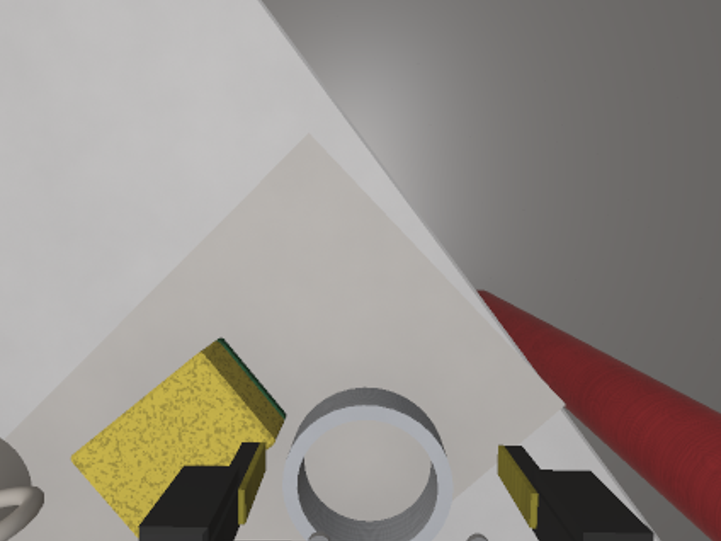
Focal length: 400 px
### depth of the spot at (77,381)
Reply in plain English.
The spot at (77,381) has a depth from the camera of 23.8 cm.

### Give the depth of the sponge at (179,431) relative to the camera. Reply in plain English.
Measured from the camera, the sponge at (179,431) is 20.6 cm away.

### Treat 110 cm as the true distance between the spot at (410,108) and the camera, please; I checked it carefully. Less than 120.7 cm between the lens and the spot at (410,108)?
Yes.

